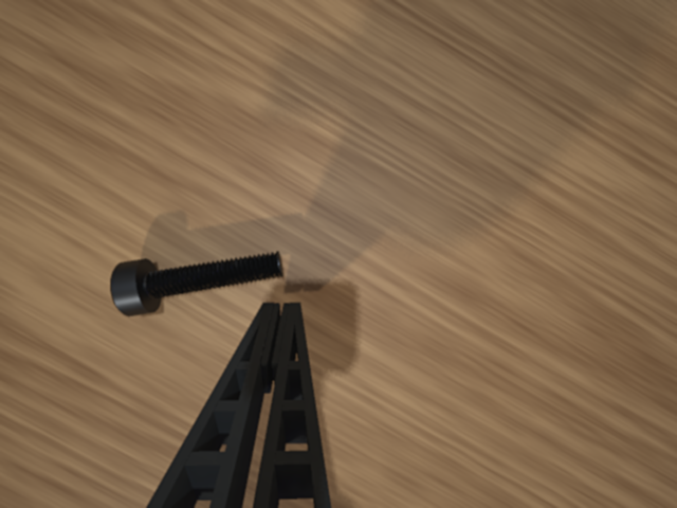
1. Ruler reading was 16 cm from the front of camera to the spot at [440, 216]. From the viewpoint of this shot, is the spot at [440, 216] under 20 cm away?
yes
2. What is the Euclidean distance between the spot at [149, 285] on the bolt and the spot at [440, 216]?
It comes to 12 cm.
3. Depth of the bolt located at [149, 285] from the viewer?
13 cm.
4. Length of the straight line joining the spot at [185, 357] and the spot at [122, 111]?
11 cm
